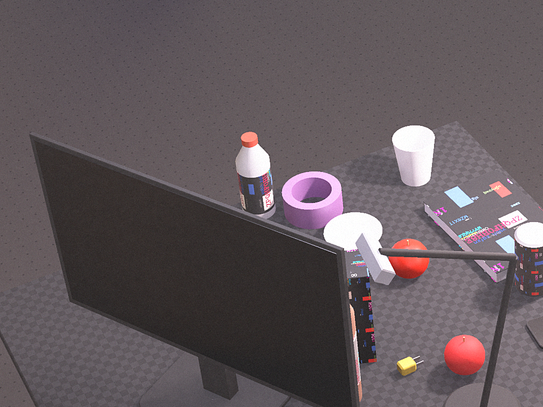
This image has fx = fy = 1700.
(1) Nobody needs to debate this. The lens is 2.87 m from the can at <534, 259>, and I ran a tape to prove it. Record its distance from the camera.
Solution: 2.87 m
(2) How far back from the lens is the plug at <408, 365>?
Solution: 2.81 m
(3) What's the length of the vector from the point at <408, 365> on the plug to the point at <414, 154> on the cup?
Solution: 0.48 m
